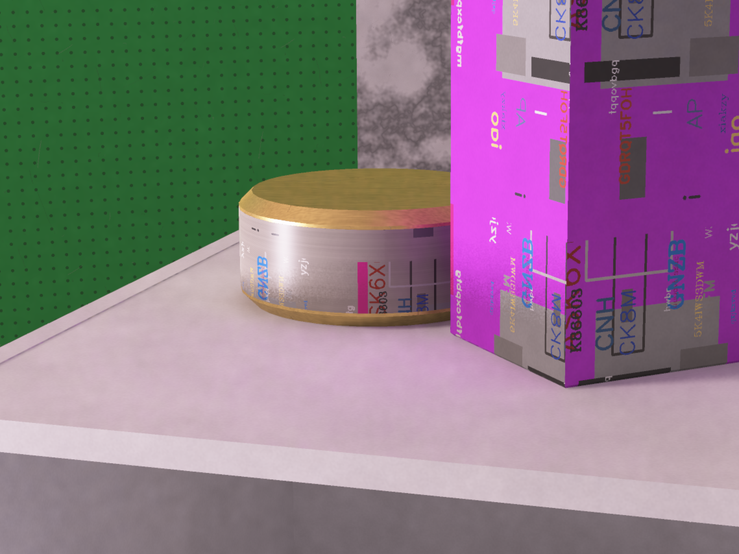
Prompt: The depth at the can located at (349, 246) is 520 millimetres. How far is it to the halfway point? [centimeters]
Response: 26 centimetres

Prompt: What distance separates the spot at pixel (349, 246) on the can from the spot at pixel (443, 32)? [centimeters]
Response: about 215.6 centimetres

